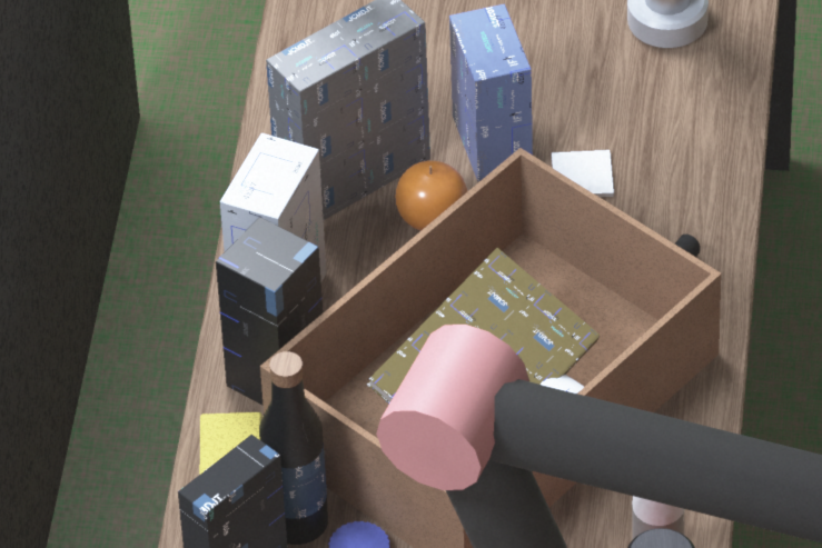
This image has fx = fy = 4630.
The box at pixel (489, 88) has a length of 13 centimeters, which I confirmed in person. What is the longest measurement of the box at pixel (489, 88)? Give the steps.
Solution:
Real size ≈ 13.0 cm, as given
No estimate is needed, so the answer is 13.0 cm.
